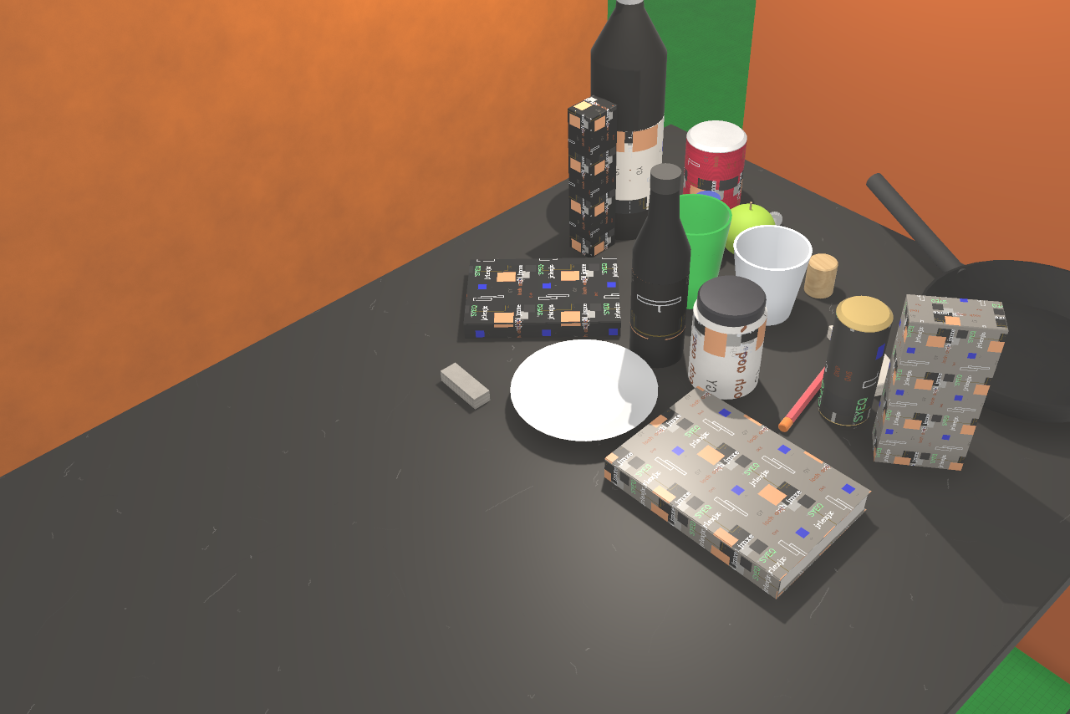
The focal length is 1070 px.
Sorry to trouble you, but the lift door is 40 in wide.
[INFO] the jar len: 5 in
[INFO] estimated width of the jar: 3 in
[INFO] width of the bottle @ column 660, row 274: 2 in
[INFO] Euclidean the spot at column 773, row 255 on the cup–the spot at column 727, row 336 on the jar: 8 in
